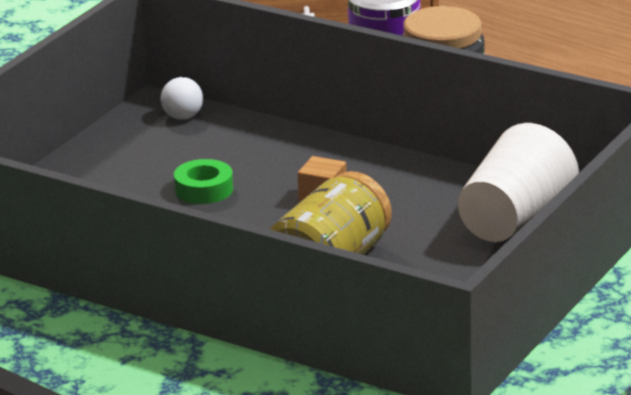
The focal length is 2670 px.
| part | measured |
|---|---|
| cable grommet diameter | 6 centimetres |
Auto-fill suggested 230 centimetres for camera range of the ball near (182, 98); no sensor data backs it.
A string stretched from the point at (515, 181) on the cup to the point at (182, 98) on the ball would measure 42 centimetres.
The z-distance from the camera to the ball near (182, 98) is 271 centimetres.
